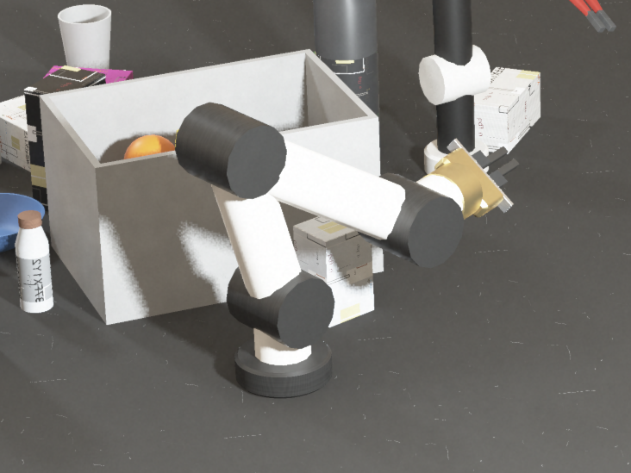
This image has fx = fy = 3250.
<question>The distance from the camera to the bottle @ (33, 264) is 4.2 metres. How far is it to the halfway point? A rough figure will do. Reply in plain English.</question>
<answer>It works out to 2.1 metres.</answer>
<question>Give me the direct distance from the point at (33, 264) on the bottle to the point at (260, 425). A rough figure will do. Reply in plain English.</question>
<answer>Straight line: 0.4 metres.</answer>
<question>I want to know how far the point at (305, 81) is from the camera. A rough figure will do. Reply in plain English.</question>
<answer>4.4 metres.</answer>
